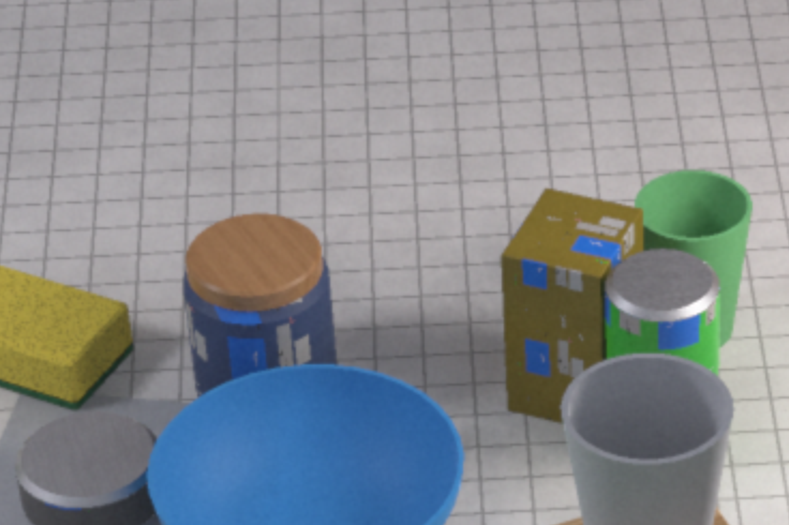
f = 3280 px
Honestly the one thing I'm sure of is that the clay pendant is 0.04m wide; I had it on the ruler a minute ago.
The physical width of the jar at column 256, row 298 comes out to 0.08m.
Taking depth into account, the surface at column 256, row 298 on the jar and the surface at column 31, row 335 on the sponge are 0.17m apart.
